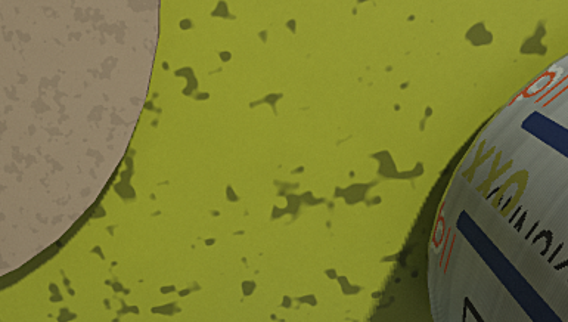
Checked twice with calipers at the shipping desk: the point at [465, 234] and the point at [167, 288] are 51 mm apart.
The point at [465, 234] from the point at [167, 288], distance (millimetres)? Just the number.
51
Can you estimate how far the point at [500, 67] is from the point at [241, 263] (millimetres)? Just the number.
52
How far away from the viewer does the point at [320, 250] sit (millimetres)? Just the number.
114
